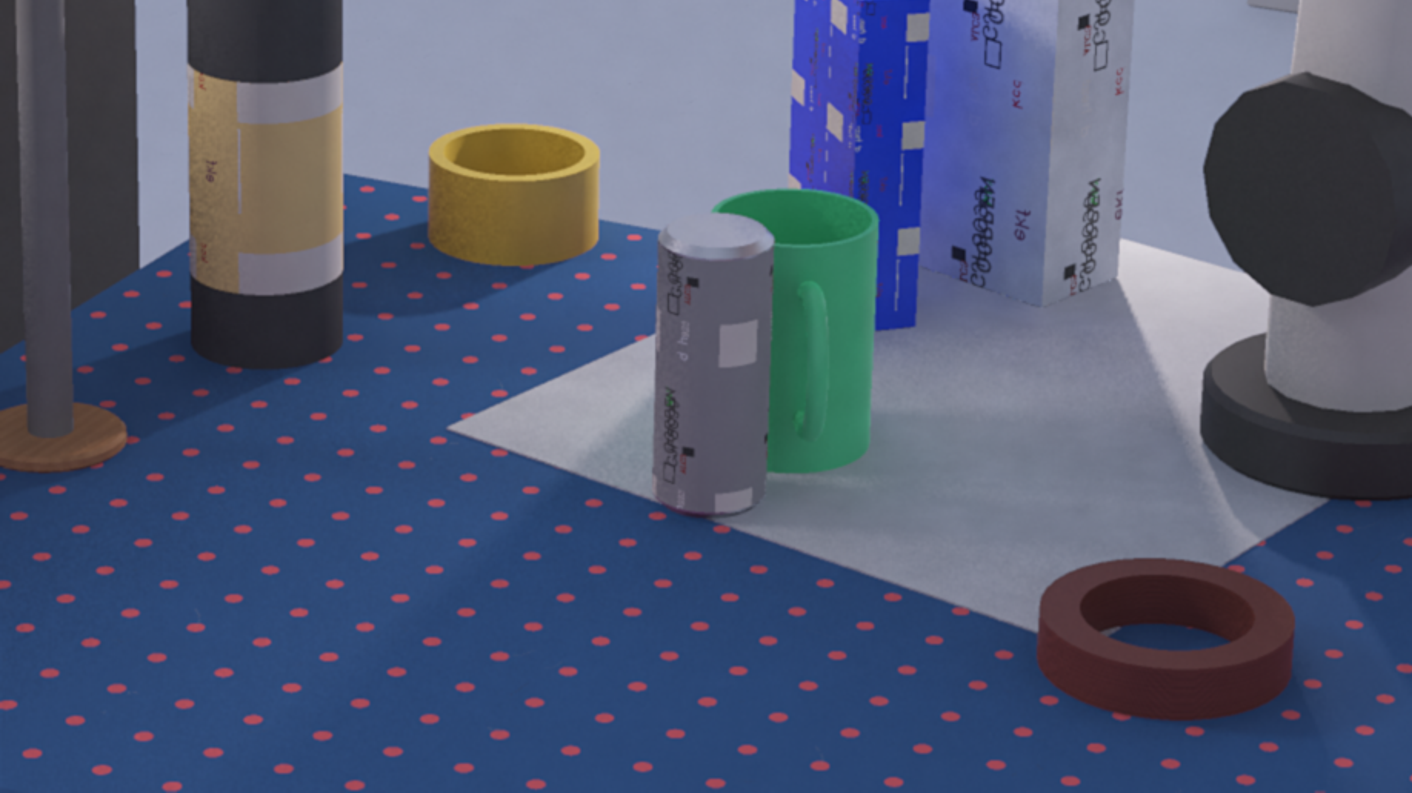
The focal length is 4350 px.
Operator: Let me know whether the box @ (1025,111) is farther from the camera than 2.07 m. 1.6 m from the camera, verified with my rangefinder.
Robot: no
